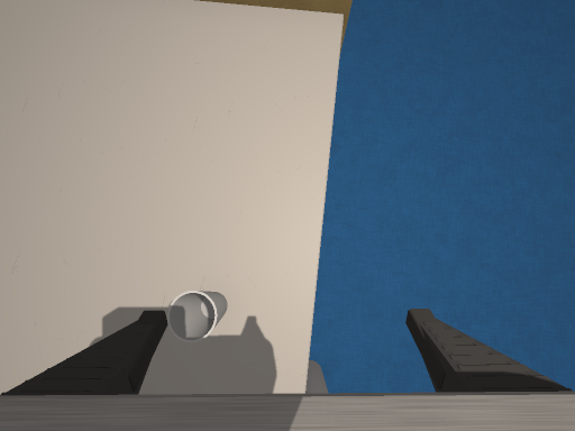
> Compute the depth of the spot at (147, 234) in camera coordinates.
The spot at (147, 234) sits about 537 millimeters away.
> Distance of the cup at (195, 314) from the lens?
It's roughly 484 millimeters from the lens.
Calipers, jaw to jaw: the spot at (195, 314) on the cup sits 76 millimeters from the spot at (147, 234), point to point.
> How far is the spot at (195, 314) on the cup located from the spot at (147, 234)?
It comes to 76 millimeters.
